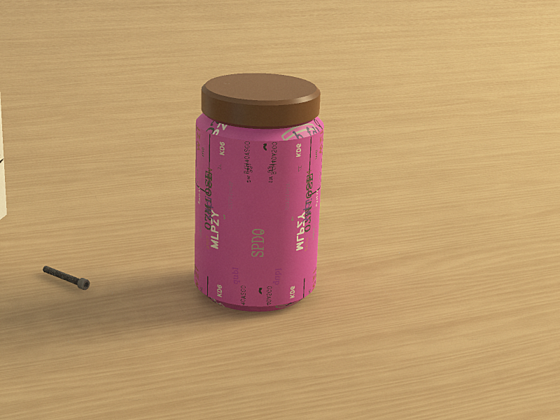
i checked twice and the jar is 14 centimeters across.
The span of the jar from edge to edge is 14 centimeters.
